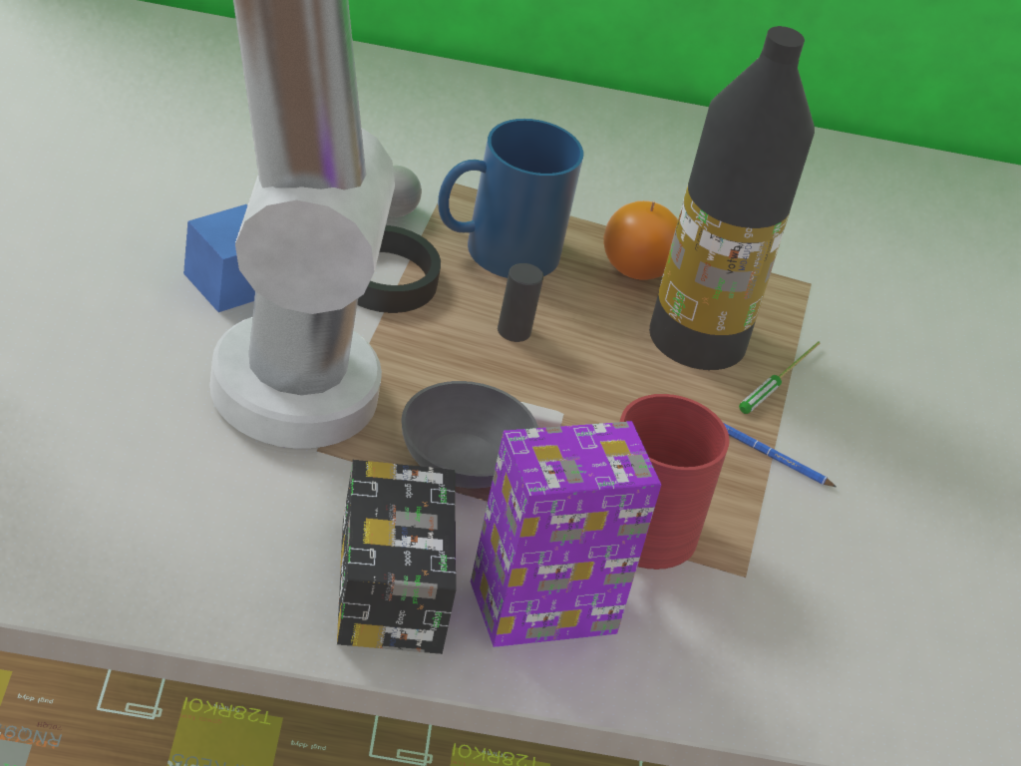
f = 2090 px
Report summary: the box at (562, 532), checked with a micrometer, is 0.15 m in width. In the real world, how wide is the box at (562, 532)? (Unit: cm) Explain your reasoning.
True size = 15.0 cm (your figure)
Answer: 15.0 cm
